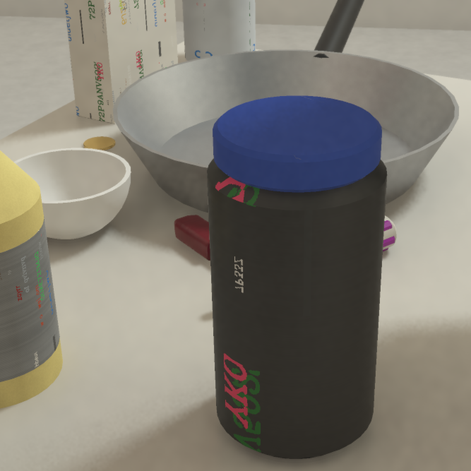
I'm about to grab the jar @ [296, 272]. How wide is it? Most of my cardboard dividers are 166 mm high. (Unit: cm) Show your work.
Distance from the camera ≈ 40.5 cm
Opposite edges: (211, 277), (380, 277)
Apparent size = 380 - 211 = 169 px
Focal length ≈ 990 px
Actual size = distance from the camera × apparent size / focal length = 40.5 × 169 / 990 = 6.9 cm
